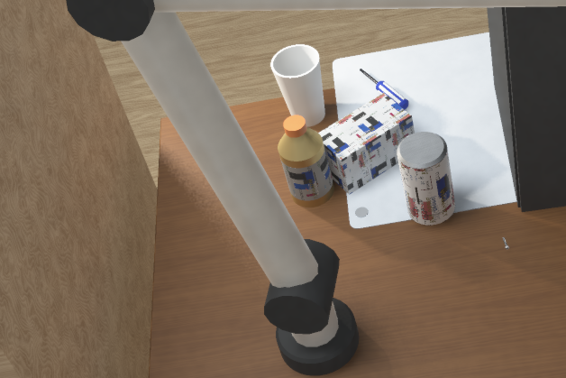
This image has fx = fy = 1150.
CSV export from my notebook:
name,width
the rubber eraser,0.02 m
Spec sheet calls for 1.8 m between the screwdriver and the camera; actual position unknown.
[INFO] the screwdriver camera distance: 1.7 m
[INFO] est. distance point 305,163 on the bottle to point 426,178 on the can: 0.2 m
